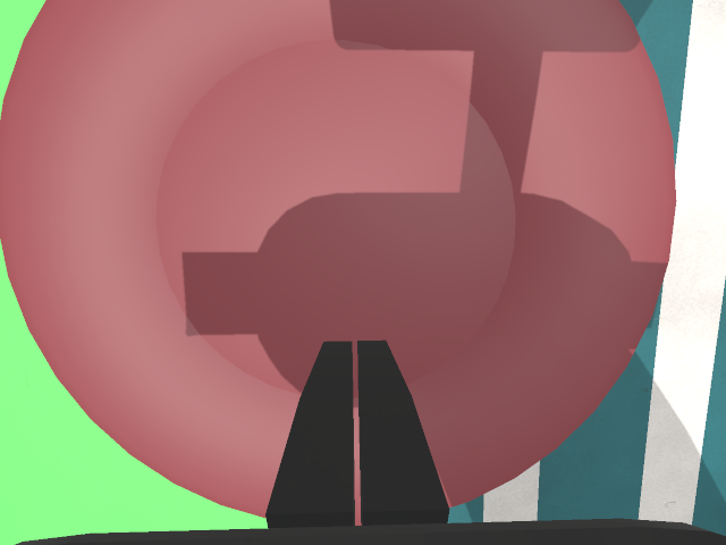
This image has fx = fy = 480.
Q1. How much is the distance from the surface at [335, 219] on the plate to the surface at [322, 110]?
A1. Approximately 34 mm.

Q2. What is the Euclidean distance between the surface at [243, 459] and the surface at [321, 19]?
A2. About 143 mm.

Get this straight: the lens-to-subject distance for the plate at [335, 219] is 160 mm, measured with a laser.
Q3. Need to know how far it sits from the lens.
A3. From what you told me, 160 mm.

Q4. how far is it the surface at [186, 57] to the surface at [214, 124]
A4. Straight line: 21 mm.

